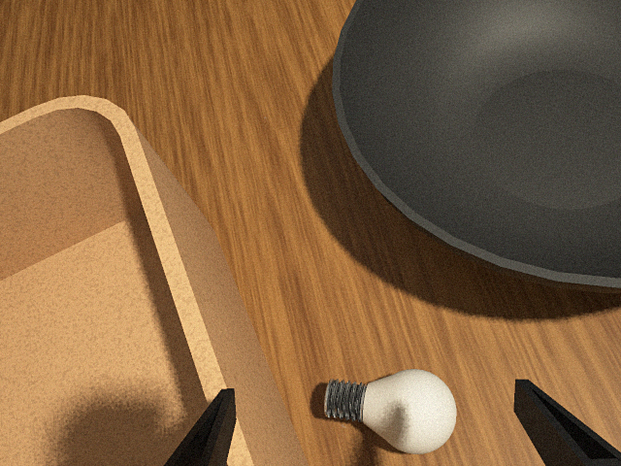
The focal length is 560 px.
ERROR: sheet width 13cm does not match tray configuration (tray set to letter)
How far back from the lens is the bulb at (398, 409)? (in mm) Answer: 182 millimetres
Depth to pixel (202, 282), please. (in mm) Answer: 179 millimetres
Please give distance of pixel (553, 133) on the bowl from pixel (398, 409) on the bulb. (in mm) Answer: 143 millimetres
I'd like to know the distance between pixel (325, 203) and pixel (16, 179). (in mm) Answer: 128 millimetres
